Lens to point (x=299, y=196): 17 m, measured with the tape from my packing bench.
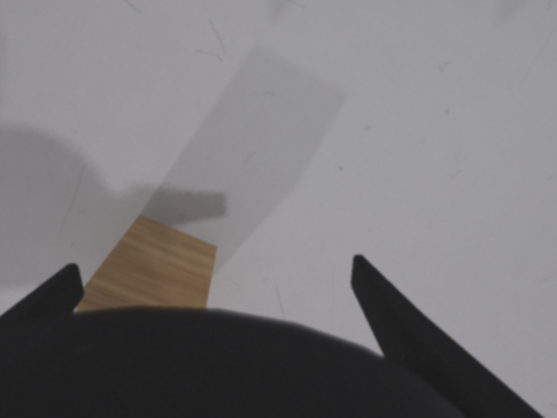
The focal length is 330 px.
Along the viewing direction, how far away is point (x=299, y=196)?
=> That 17 m doesn't fit this picture. I'd estimate 17 cm.
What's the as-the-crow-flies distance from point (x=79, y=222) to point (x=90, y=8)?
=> 10.1 cm.
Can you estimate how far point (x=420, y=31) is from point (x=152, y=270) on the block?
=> 15.2 cm.
